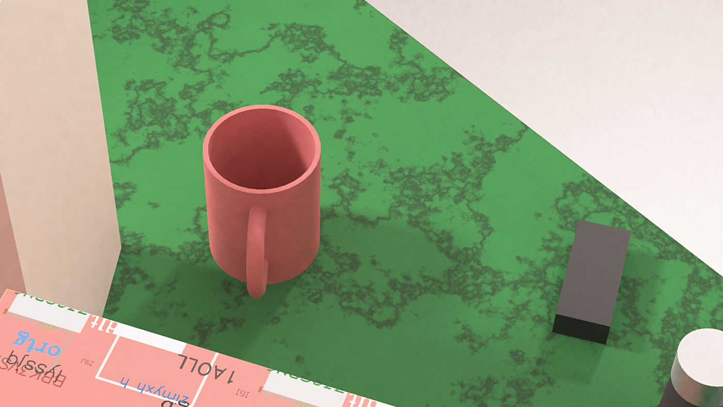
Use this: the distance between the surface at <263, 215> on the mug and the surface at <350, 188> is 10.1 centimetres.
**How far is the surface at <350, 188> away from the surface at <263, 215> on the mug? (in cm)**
10.1 centimetres

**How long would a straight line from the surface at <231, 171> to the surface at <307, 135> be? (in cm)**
5.1 centimetres

